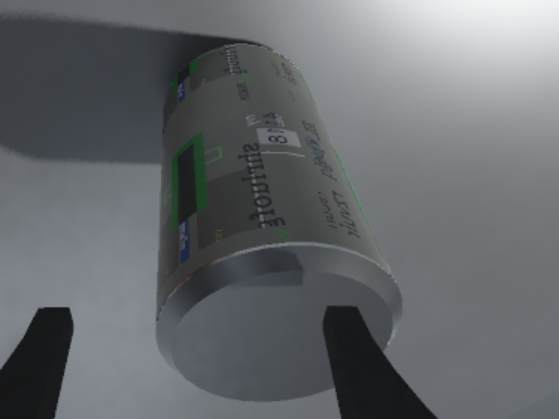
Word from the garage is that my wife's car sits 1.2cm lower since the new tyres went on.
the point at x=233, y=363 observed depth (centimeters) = 13.5
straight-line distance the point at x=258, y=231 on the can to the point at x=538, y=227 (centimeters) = 24.7
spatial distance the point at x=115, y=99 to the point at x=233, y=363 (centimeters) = 13
